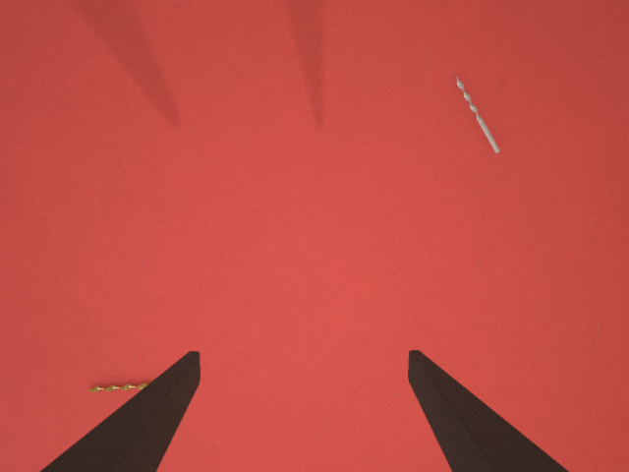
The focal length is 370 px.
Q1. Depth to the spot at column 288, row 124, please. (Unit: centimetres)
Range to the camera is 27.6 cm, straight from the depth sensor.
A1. 27.6

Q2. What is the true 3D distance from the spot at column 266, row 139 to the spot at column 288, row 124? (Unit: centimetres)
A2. 1.9

